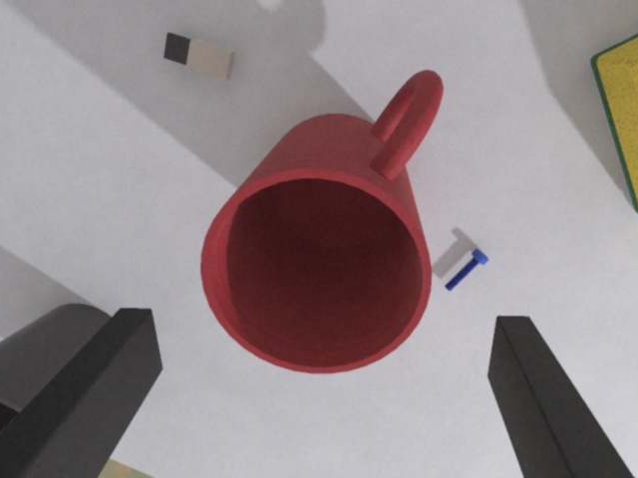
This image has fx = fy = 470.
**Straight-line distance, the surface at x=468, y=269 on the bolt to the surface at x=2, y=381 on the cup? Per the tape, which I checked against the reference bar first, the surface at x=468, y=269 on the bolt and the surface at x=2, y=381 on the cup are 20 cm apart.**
That's given as 20 cm.

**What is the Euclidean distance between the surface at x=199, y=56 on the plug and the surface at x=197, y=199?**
Straight line: 6.5 cm.

